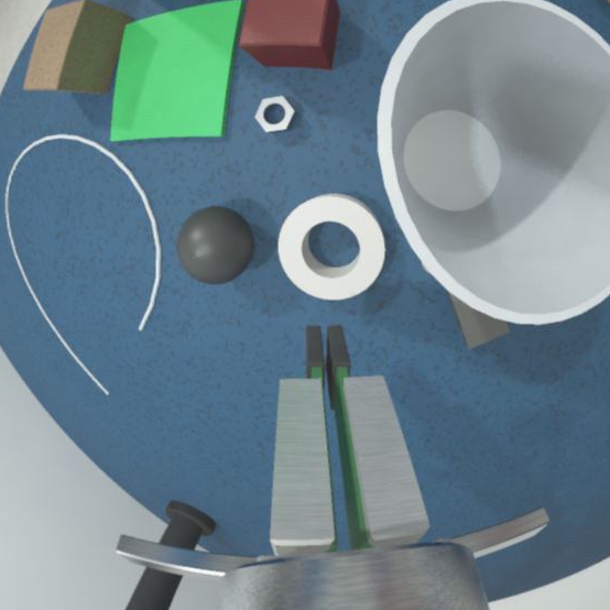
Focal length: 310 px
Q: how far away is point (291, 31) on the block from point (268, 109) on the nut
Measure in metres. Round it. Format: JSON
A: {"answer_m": 0.05}
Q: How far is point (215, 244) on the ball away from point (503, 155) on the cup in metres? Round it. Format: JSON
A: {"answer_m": 0.16}
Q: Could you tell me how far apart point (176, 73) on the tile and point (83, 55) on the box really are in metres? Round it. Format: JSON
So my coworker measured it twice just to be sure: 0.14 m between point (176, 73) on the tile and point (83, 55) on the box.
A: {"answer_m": 0.14}
